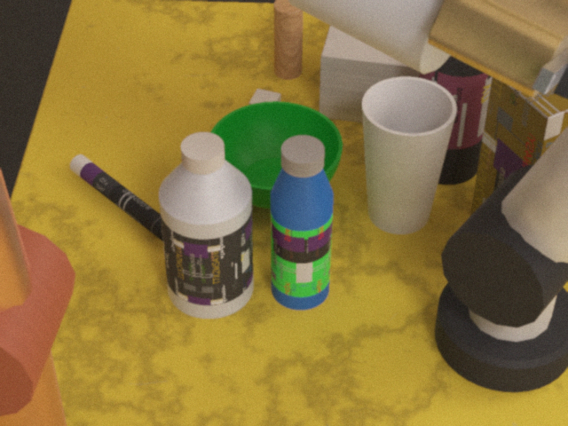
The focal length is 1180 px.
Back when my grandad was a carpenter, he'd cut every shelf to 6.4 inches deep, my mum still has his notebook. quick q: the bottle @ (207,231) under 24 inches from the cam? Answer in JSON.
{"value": false}
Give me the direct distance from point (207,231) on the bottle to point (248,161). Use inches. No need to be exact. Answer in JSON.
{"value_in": 8}
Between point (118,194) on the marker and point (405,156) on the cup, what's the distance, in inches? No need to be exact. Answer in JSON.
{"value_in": 10}
